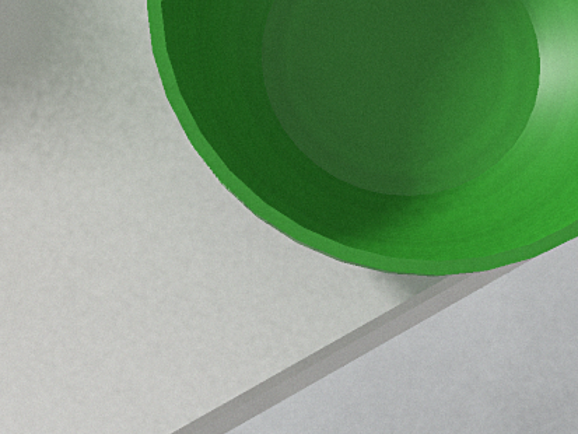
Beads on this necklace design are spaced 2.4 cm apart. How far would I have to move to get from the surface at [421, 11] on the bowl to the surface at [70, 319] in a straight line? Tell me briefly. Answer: Just about 10.5 cm.
